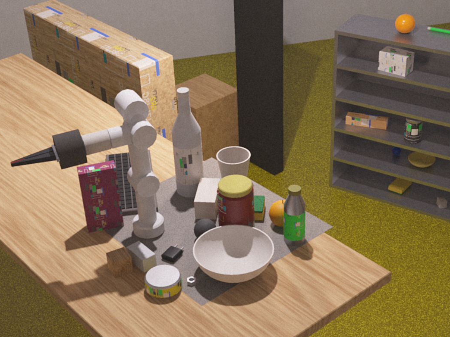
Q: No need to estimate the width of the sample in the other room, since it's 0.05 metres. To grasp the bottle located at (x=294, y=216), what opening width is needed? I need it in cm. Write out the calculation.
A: Depth ≈ 190.3 cm
Edges: (283, 215), (305, 215)
Span in the image = 305 - 283 = 22 px
Focal length ≈ 800 px
Real span = depth · span in the image / focal length = 190.3 · 22 / 800 = 5.2 cm
